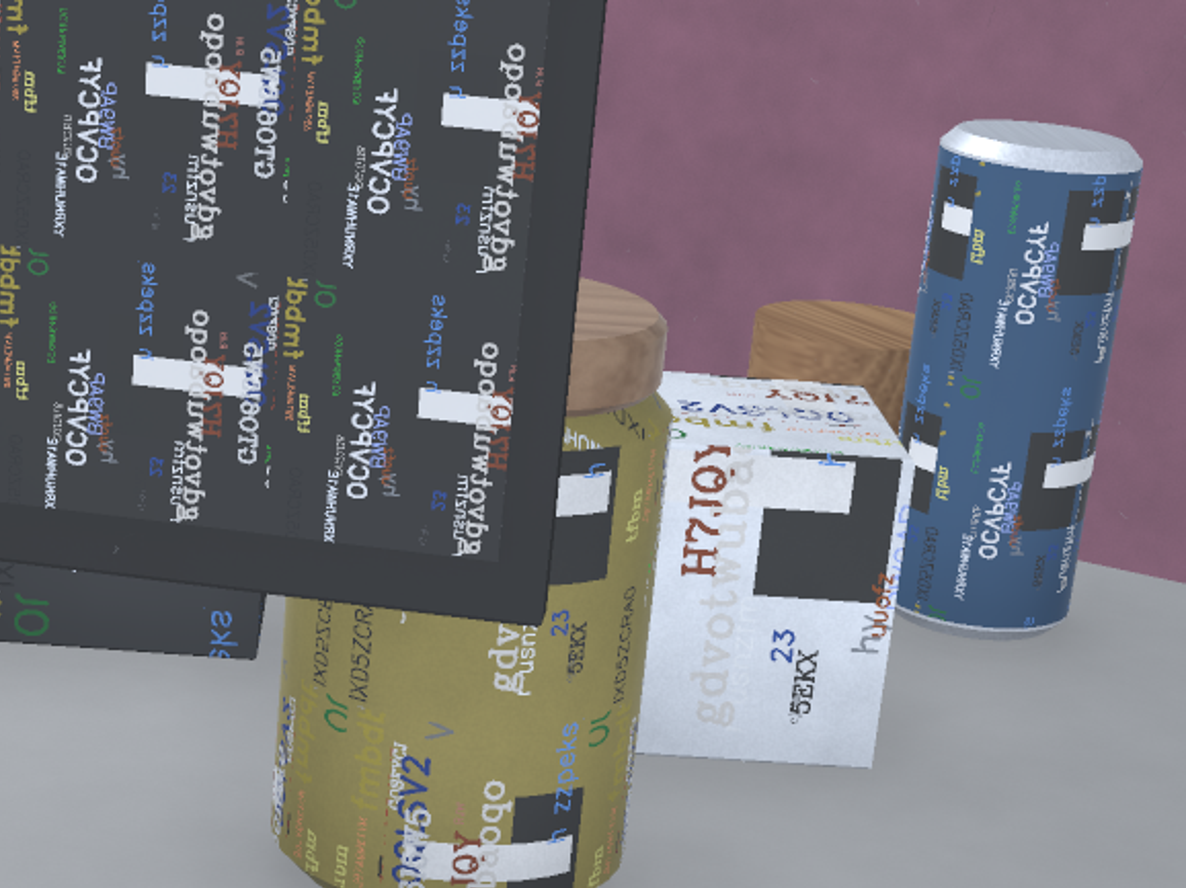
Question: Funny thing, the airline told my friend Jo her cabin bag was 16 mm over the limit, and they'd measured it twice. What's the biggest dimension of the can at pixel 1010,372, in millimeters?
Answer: 138 mm

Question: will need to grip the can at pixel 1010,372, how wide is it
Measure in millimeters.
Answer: 52 mm

